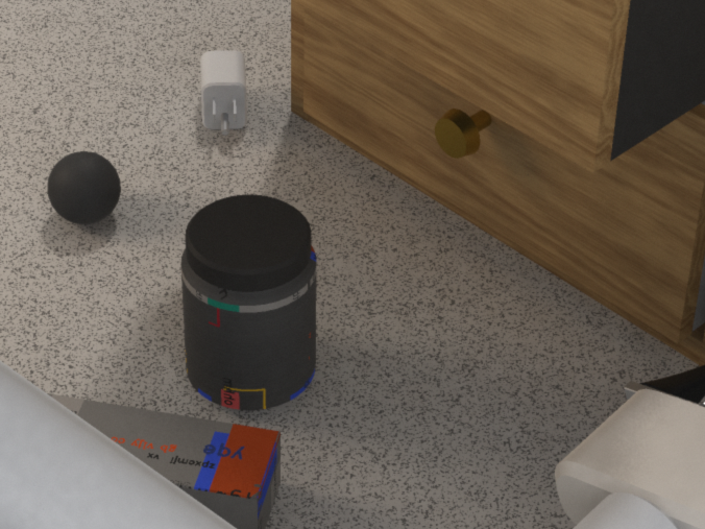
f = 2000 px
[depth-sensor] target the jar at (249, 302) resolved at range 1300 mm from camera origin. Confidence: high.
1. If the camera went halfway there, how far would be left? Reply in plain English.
Going by the figure you gave, it's 650 mm.
